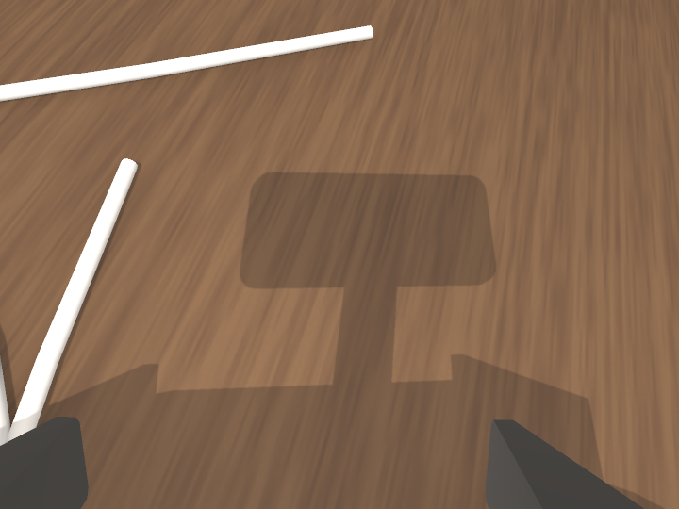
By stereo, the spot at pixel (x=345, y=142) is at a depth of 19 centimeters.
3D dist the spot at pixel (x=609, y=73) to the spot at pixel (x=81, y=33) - 22.3 centimeters
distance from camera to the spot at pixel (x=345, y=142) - 19 centimeters
